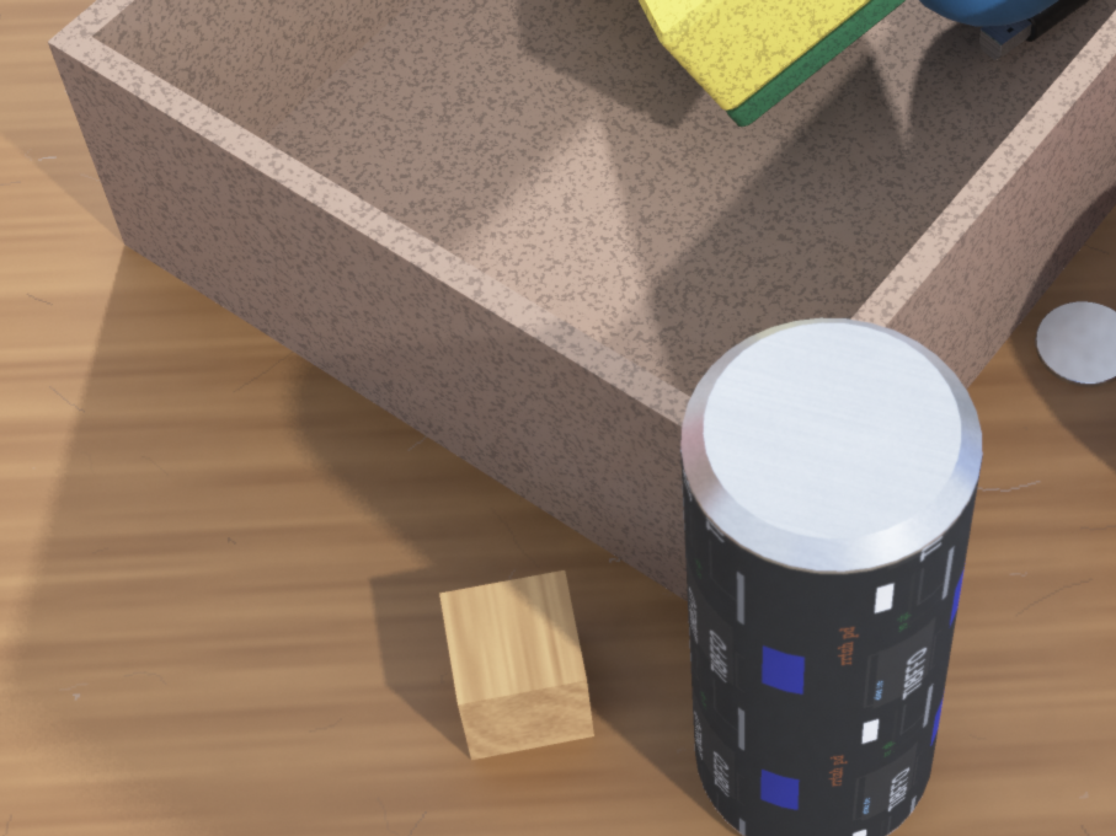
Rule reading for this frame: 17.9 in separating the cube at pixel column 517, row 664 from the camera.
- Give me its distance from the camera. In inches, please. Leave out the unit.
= 17.9
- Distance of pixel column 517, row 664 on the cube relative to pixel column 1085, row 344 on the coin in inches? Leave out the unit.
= 6.3
